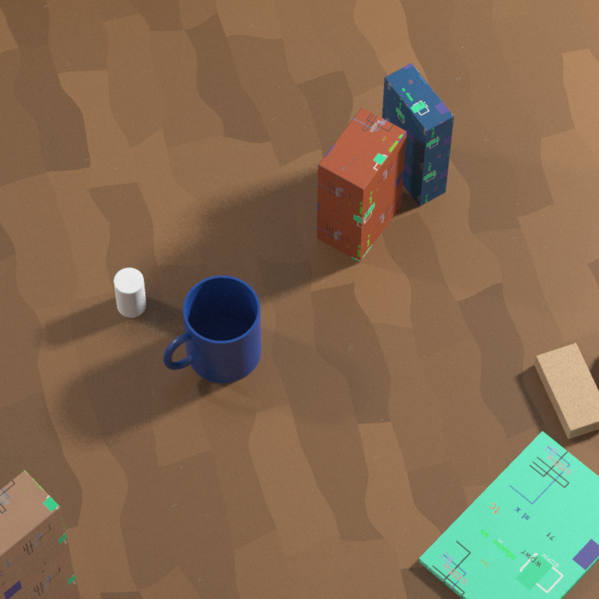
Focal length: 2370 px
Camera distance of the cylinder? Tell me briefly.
Somewhere near 2.82m.

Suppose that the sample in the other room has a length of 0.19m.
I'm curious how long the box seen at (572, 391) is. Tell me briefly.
It's about 0.11m long.

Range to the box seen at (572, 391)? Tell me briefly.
Looks like 2.81m.

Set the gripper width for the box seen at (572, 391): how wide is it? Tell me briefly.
I'd say 0.06m.

